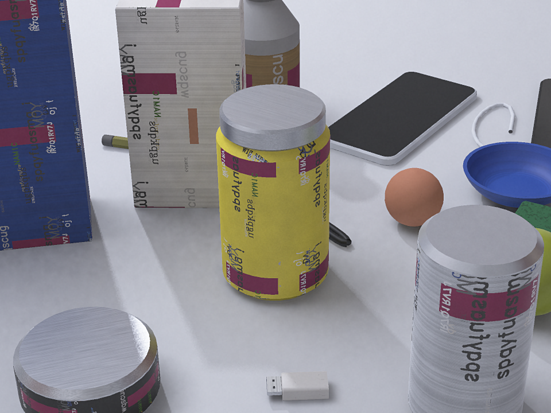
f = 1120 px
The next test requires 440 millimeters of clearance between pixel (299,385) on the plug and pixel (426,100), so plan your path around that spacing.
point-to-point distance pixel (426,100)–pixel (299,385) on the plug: 393 millimeters
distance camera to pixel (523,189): 862 millimeters
